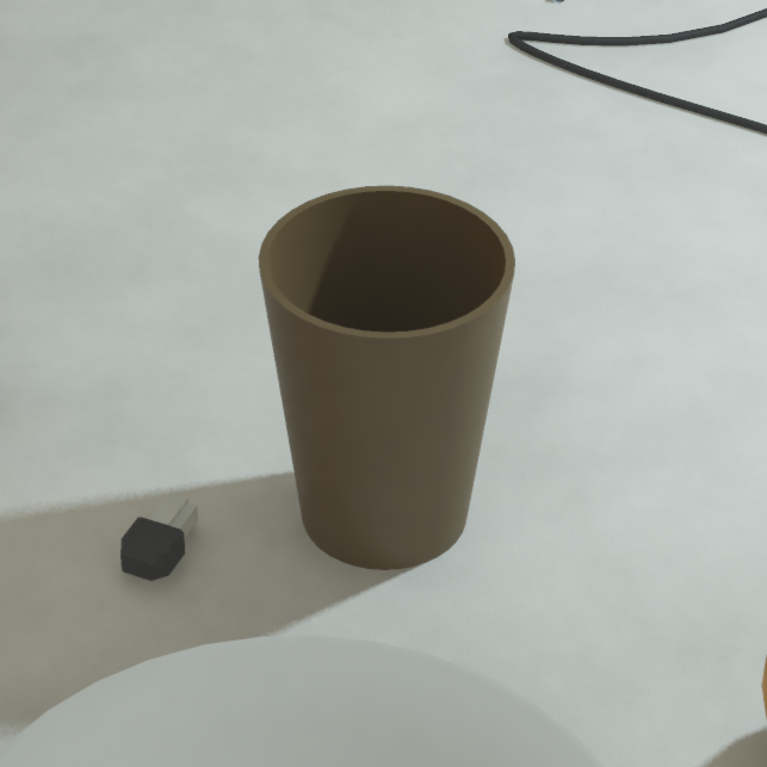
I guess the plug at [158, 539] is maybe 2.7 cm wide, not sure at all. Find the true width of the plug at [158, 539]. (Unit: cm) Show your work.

Depth ≈ 82.5 cm
Endpoints: (136, 520), (183, 555)
Apparent span = √((183 - 136)² + (555 - 520)²) = 59 px
Focal length ≈ 2500 px
Real span = depth × apparent span / focal length = 82.5 × 59 / 2500 = 1.9 cm
